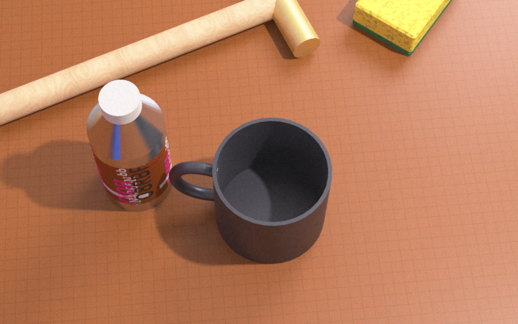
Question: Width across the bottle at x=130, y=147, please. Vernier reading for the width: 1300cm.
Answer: 1300cm can't be right. It looks like about 5.7cm.

